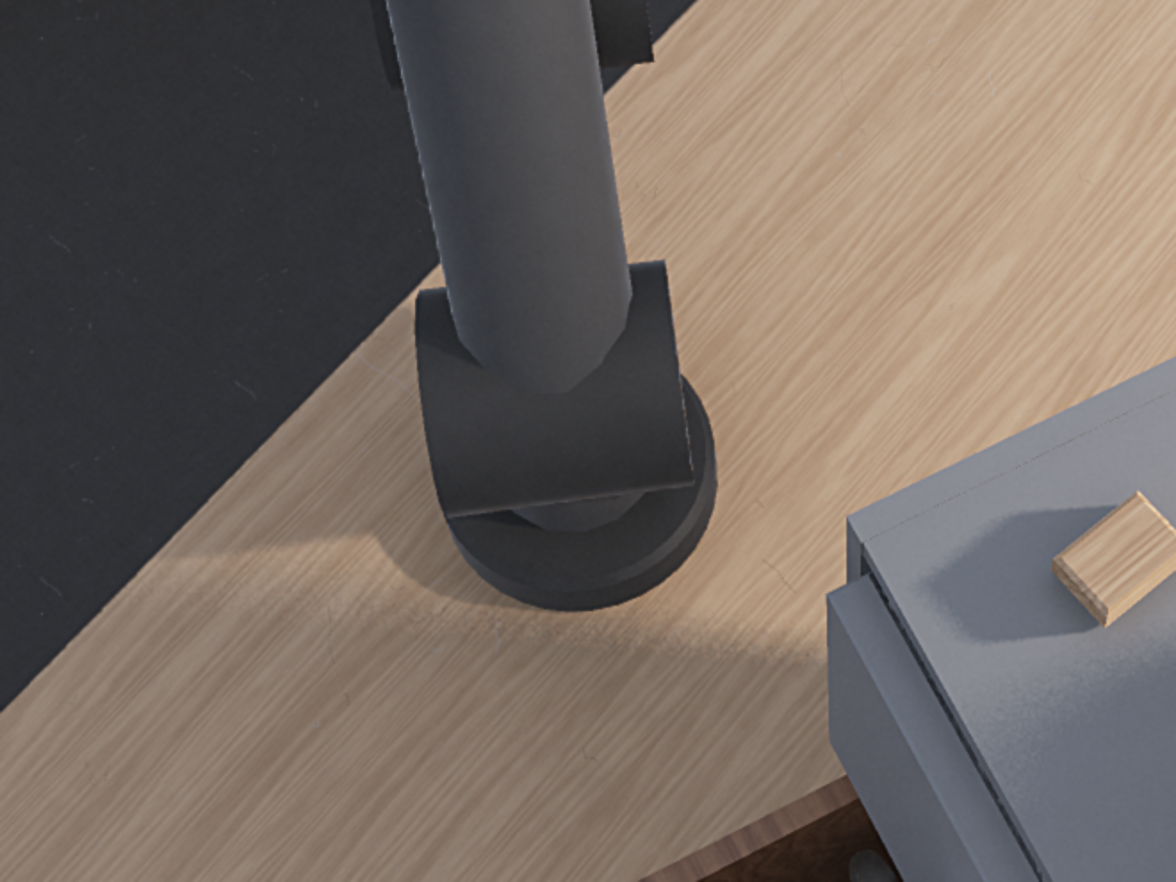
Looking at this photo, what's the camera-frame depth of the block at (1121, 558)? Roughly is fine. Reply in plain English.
58 cm, roughly.
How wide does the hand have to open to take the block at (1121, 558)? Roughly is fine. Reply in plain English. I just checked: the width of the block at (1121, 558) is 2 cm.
2 cm wide.
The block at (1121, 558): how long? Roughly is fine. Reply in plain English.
3 cm.
